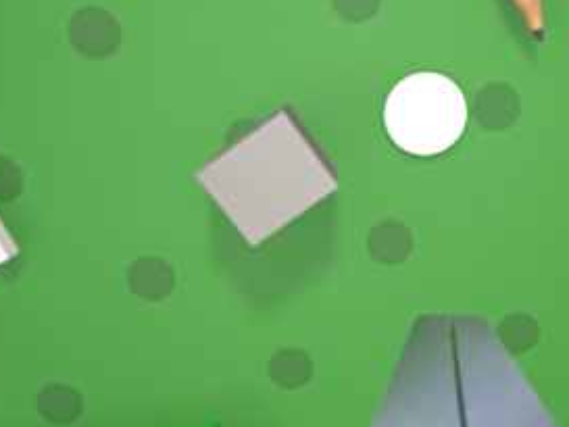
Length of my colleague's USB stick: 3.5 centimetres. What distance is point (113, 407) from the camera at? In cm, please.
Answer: 20.5
